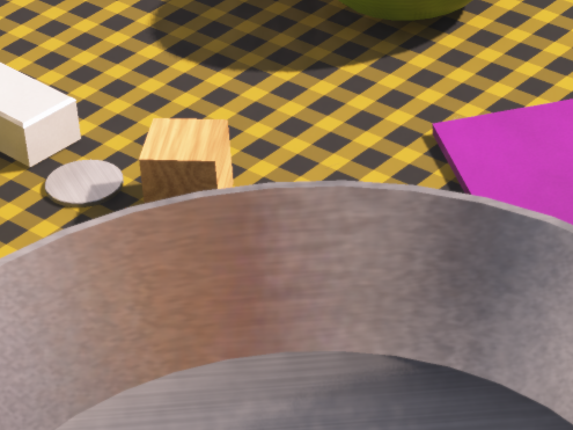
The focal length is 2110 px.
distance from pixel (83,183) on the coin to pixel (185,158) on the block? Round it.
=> 2 inches
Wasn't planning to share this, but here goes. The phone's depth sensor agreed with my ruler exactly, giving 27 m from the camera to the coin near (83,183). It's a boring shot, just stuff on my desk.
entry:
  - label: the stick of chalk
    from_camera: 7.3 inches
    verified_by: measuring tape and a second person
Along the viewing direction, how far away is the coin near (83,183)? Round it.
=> That 27 m doesn't fit this picture. I'd estimate 27 inches.
